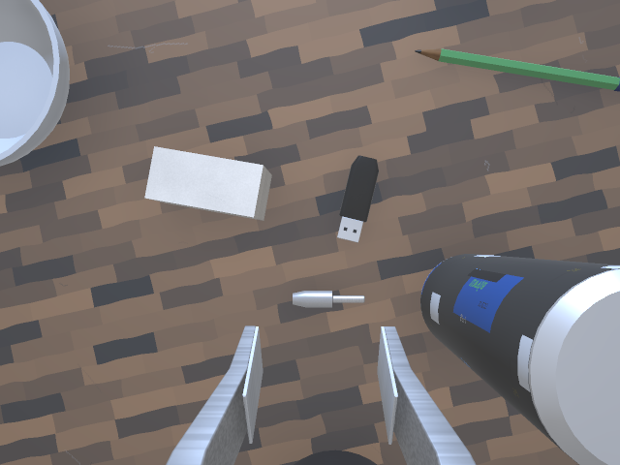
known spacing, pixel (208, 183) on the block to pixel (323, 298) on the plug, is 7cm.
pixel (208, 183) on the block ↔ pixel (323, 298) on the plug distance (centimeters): 7
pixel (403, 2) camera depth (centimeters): 19
